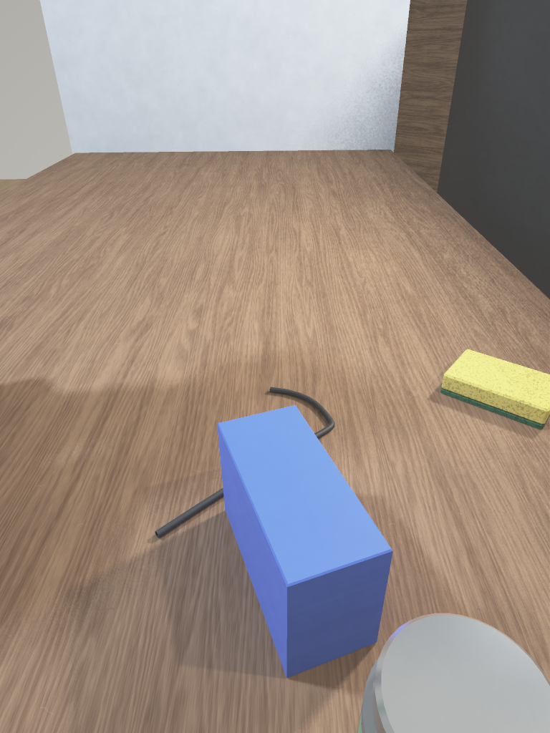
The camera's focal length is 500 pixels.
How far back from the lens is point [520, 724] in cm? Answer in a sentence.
The camera is 16.4 centimeters from point [520, 724].
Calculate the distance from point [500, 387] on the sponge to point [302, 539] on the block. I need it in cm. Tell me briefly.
Straight line: 33.3 centimeters.
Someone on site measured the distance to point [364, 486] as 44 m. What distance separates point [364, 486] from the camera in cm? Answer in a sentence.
That 44 m doesn't fit this picture. I'd estimate 44.3 centimeters.
